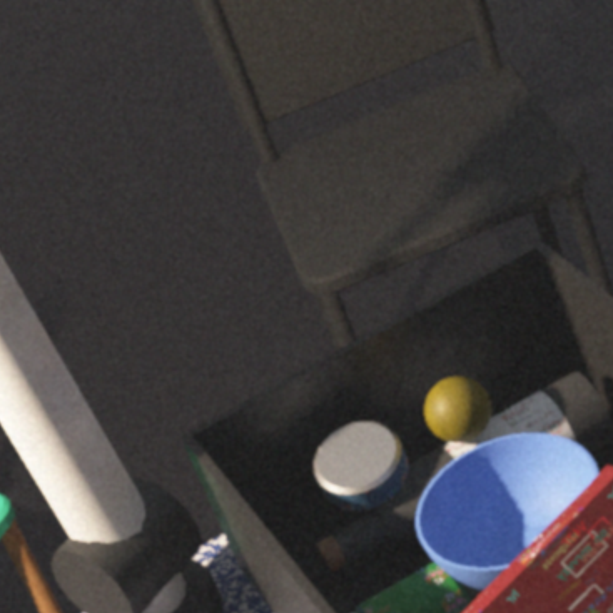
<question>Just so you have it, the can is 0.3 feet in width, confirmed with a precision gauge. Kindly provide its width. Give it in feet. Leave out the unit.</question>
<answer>0.3</answer>
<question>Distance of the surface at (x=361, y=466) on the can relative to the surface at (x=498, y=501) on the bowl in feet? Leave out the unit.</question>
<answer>0.5</answer>
